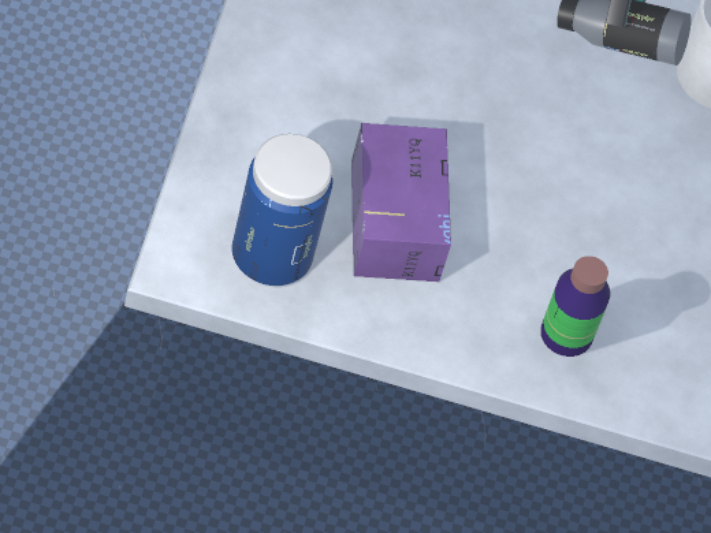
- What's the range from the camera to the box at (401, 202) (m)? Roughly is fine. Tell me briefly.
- Its depth is about 3.2 m.
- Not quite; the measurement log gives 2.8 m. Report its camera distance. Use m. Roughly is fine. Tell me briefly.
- It's 2.8 m away.
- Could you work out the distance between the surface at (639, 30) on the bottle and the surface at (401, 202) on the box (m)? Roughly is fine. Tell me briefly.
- Straight line: 0.3 m.
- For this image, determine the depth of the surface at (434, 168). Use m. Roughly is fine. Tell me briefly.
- It's 2.8 m away.
